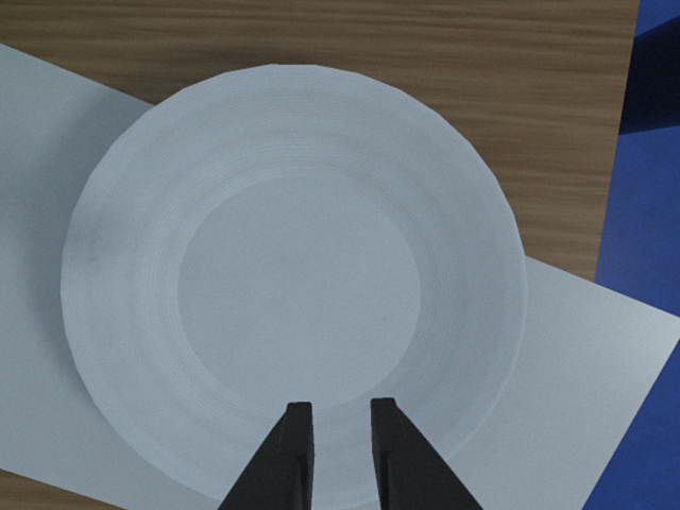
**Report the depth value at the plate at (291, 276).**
21.6 cm

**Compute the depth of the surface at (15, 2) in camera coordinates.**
19.5 cm

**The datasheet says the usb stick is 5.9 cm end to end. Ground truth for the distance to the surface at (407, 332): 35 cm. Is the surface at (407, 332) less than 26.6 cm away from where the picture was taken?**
no

